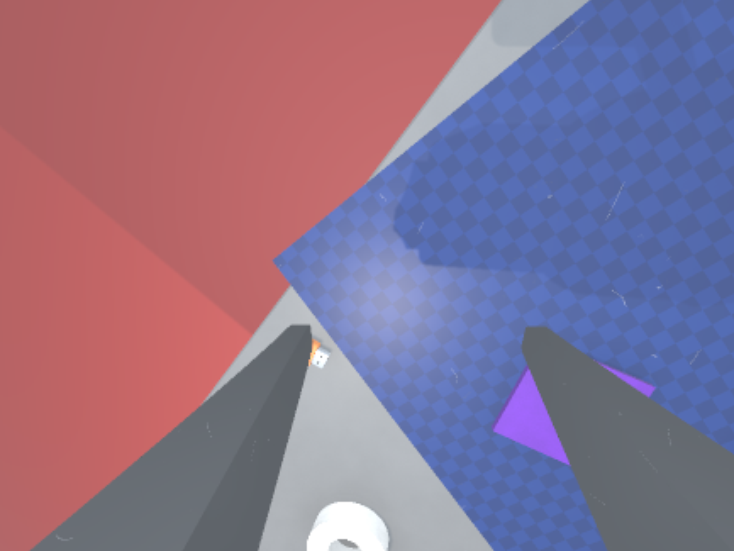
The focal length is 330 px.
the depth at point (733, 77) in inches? That's 7 inches.
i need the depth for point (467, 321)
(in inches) Around 9.2 inches.
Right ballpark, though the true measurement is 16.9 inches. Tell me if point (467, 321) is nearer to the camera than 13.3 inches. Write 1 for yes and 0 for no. 0
